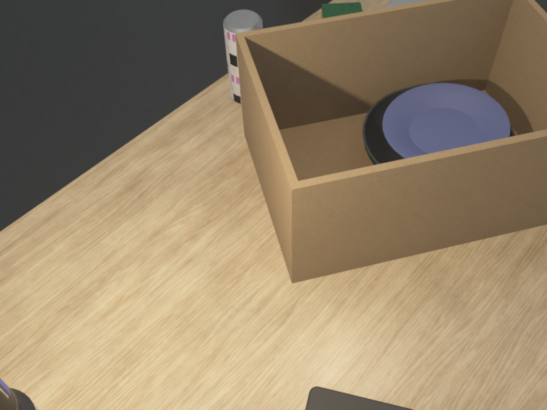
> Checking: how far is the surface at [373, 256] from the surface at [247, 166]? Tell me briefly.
Looks like 22.5 centimetres.
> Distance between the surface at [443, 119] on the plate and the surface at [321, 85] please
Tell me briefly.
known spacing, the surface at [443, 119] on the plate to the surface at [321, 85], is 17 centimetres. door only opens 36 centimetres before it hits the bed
The stated value is 17 centimetres.
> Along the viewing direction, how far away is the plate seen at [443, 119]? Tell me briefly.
80.7 centimetres from the camera.
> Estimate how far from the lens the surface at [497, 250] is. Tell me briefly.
That's 72.6 centimetres.
